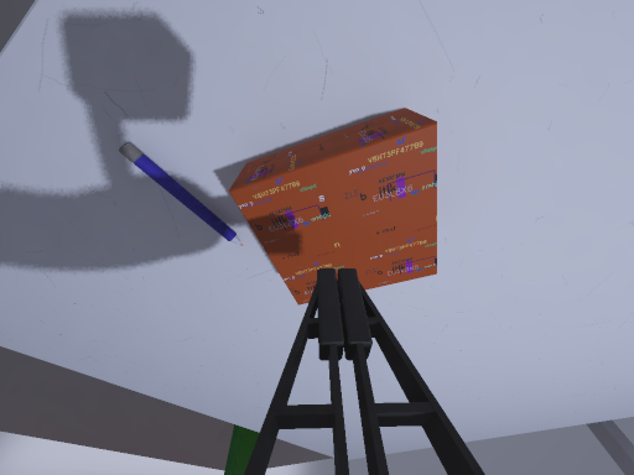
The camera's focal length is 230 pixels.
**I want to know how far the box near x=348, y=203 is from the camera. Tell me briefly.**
It's roughly 5.2 in from the lens.

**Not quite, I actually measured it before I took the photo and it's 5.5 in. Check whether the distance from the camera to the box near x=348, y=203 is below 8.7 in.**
yes

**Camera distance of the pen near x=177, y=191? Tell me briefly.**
6.9 in.

